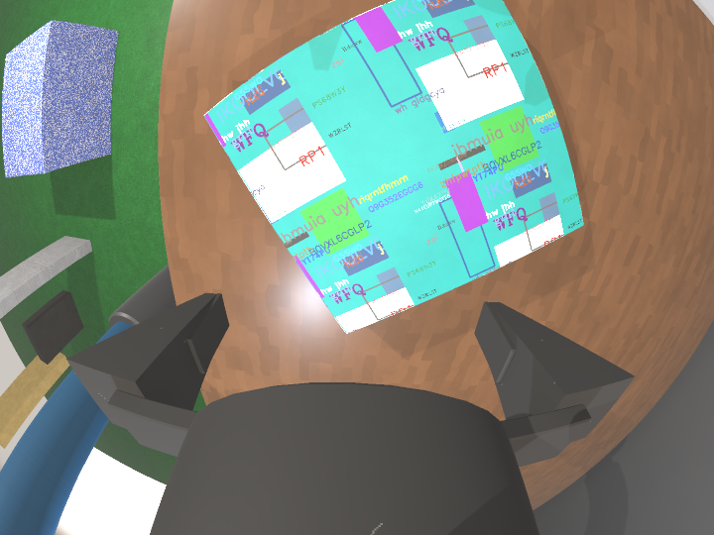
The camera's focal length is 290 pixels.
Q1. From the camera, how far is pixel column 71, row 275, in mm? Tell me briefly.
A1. Estimated at 1209 millimetres.

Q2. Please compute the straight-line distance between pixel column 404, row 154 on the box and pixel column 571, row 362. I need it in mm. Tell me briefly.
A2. About 148 millimetres, straight-line.

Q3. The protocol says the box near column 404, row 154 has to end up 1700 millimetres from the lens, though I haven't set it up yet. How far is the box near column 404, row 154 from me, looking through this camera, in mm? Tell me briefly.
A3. Approximately 173 millimetres.

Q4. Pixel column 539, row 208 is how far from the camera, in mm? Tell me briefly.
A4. About 181 millimetres from the camera.

